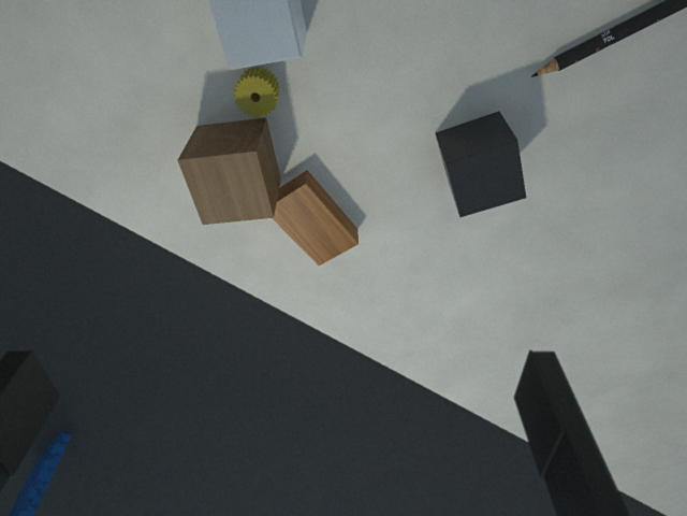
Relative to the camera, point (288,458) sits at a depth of 233.4 centimetres.
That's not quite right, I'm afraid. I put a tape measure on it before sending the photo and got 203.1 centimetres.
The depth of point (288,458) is 203.1 centimetres.
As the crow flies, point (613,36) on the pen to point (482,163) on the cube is 8.2 centimetres.
